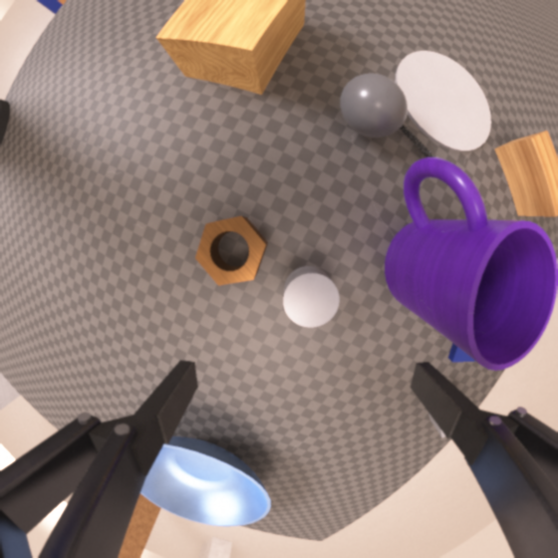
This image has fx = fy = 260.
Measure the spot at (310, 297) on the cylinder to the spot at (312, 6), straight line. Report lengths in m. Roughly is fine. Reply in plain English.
The direct distance between the spot at (310, 297) on the cylinder and the spot at (312, 6) works out to 0.24 m.
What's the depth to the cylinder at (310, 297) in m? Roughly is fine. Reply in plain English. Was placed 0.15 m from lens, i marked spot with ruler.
In camera coordinates, the cylinder at (310, 297) has a depth of 0.15 m.
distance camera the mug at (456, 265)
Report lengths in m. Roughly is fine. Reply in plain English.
The mug at (456, 265) is at a depth of 0.09 m.
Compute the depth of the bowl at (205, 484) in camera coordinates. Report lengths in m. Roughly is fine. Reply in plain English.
The distance between the lens and the bowl at (205, 484) is 0.22 m.
